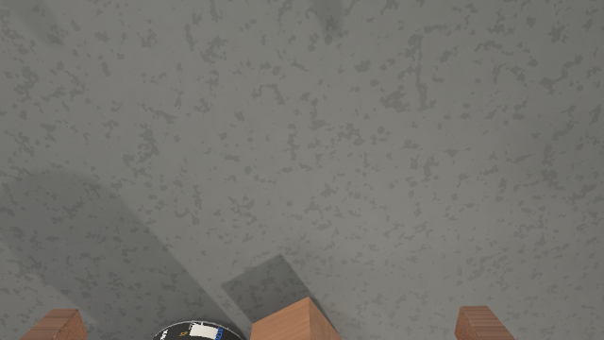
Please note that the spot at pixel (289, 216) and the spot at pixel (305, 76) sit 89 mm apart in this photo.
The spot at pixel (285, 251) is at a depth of 222 mm.
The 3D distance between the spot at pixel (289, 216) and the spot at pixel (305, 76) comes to 89 mm.
